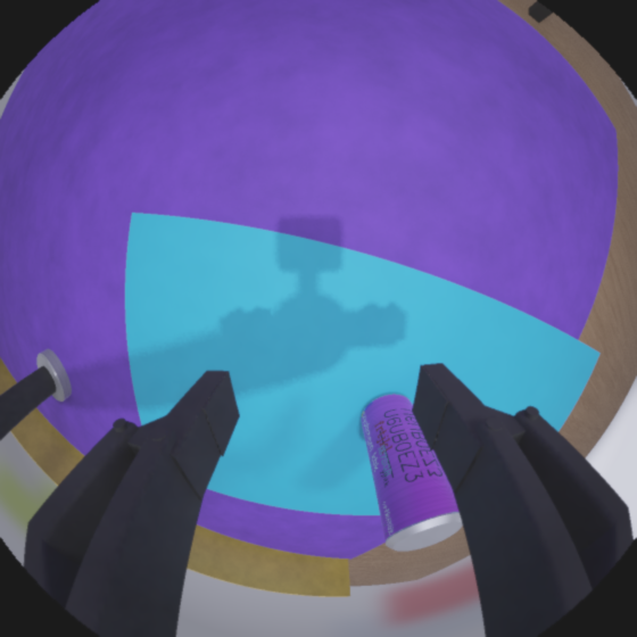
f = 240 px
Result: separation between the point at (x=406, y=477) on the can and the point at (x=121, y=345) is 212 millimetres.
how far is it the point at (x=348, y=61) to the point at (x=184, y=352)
221 millimetres

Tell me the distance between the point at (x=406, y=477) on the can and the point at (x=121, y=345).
212 millimetres

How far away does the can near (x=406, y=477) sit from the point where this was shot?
87 millimetres

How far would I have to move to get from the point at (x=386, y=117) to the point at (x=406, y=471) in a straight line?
187 millimetres

